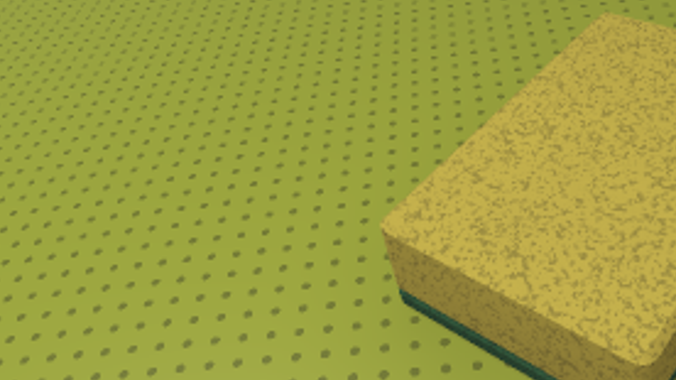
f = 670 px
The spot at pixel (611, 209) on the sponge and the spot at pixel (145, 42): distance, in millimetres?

254

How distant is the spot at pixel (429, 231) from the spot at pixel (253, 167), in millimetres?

104

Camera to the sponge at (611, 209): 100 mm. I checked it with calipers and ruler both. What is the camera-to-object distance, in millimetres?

100

